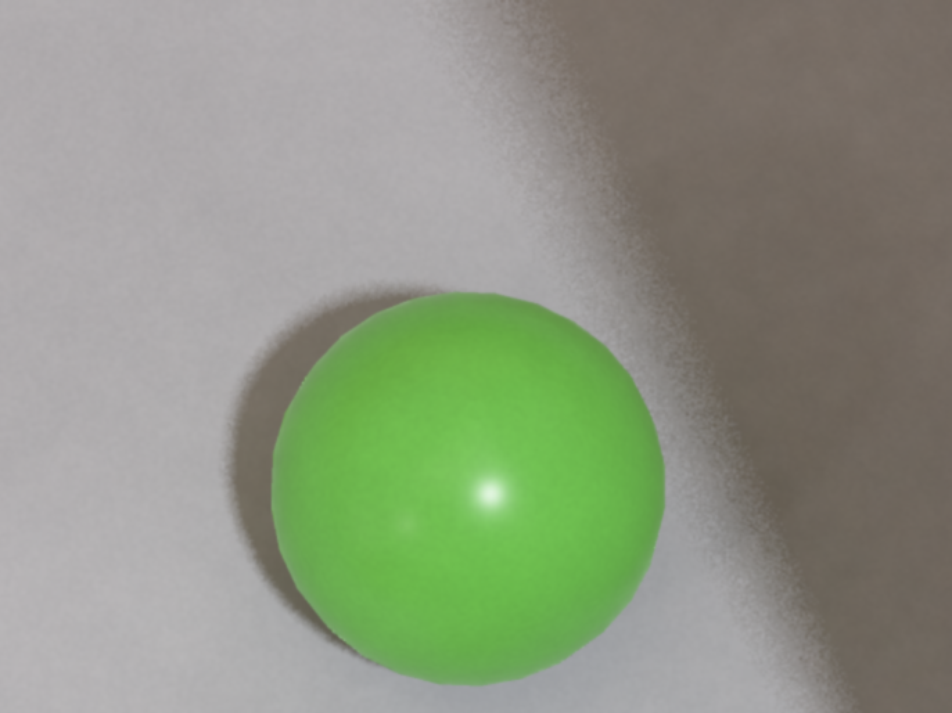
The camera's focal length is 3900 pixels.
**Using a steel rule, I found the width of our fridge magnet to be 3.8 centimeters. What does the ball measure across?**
3.9 centimeters

